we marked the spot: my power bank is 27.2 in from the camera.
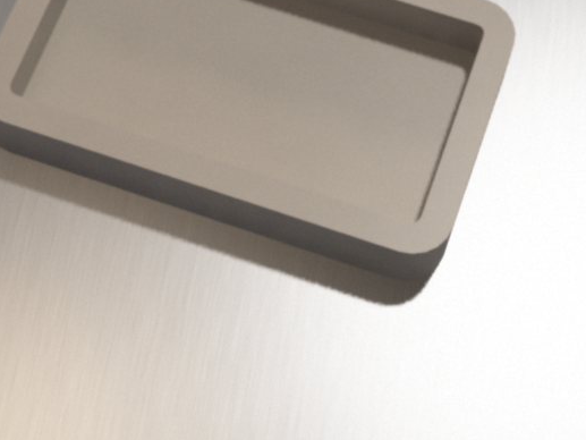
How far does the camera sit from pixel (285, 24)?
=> approximately 15.6 in
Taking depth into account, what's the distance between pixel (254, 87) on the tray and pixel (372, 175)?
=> approximately 1.3 in
